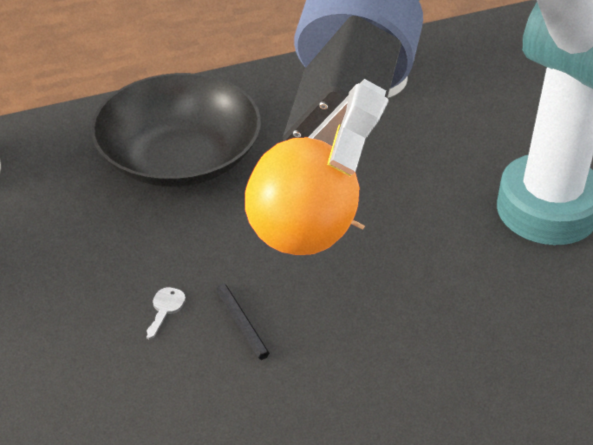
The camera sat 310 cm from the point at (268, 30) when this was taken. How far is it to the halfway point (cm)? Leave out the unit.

155

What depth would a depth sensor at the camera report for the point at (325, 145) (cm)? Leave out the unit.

64.9

